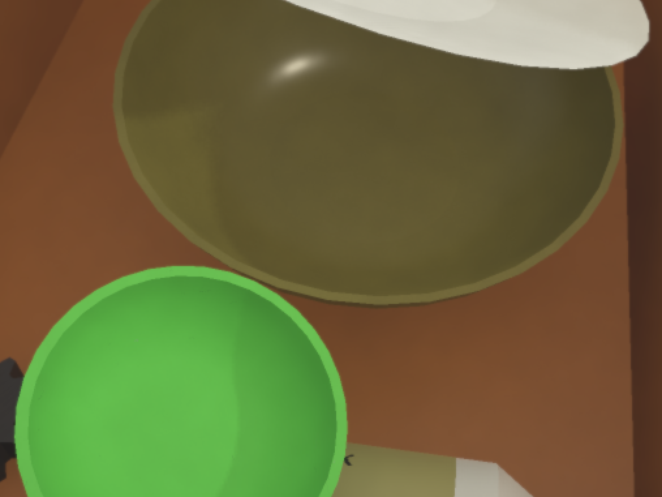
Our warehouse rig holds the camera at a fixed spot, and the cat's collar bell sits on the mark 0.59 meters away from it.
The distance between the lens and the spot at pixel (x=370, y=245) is 0.36 meters.
